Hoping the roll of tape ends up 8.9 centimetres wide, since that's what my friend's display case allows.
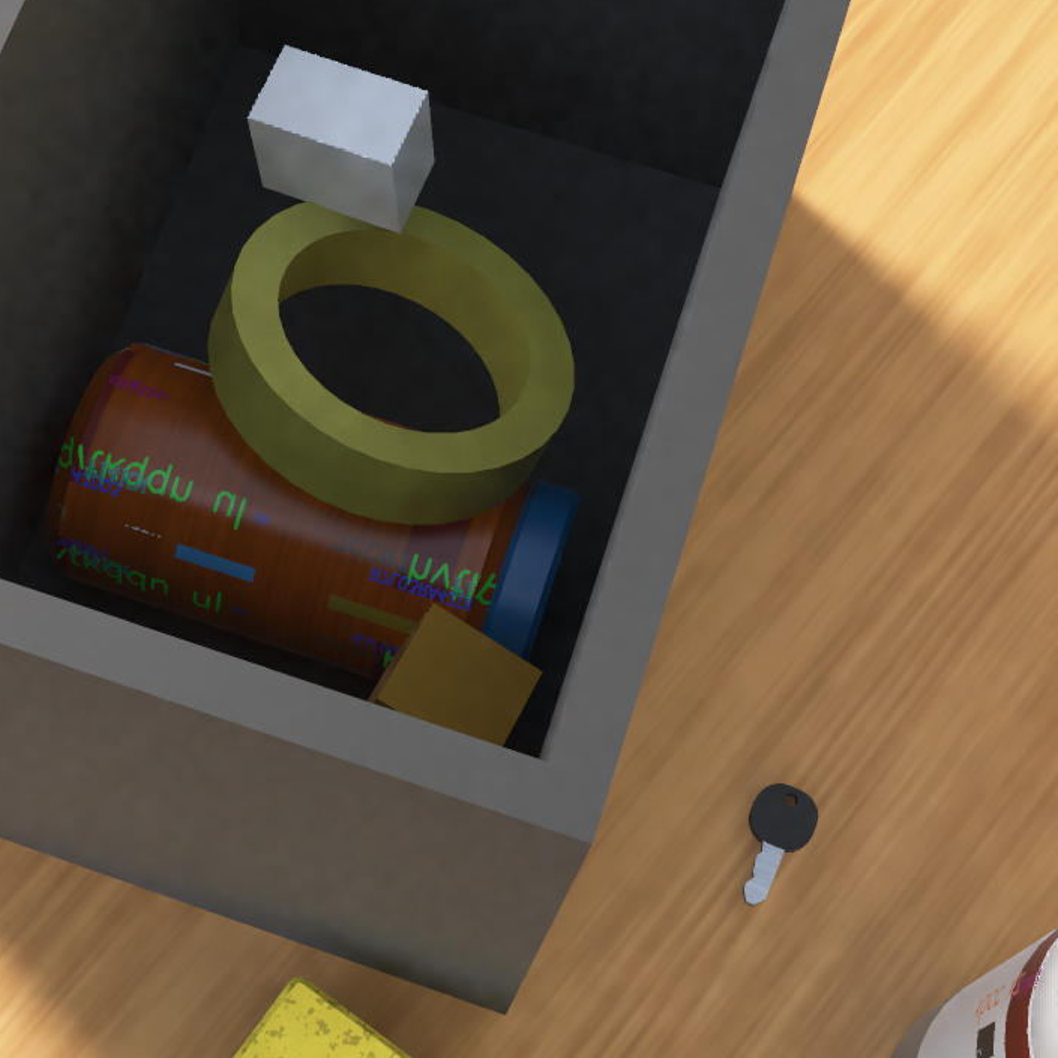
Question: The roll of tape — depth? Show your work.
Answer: Real span ≈ 10.0 cm
Edge pixels: (228, 280), (548, 440)
Span in the image = sqrt((548 - 228)^2 + (440 - 280)^2) = 358 px
Focal length ≈ 2300 px
Distance from the camera = focal length * real span / span in the image = 2300 * 10.0 / 358 = 64.2 cm
